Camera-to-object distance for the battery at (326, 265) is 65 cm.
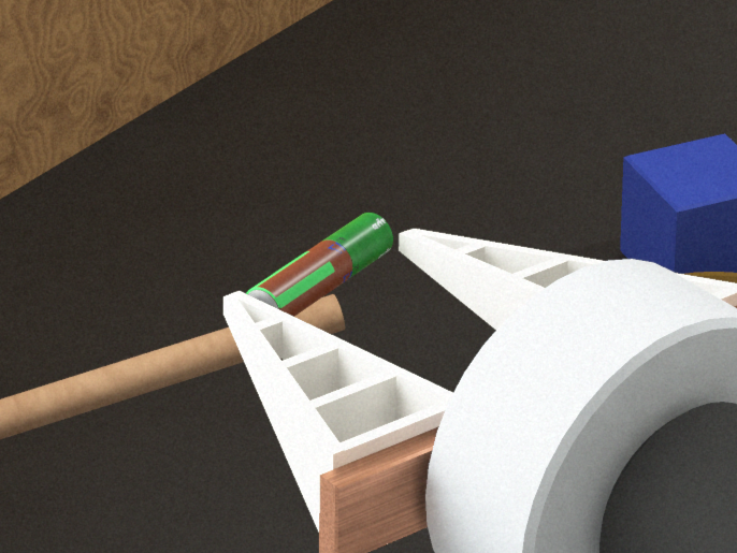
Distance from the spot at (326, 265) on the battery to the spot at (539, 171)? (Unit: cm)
about 65.5 centimeters
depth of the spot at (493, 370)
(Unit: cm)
about 57.2 centimeters
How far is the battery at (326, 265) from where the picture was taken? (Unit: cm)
65 centimeters
